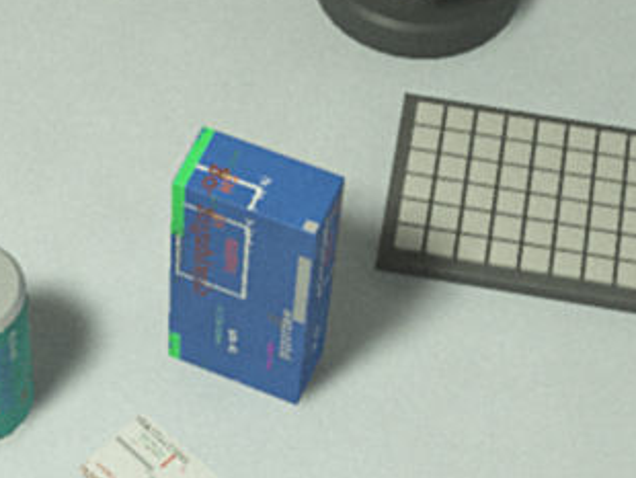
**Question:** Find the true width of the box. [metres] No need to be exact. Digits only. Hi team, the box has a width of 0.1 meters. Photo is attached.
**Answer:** 0.1

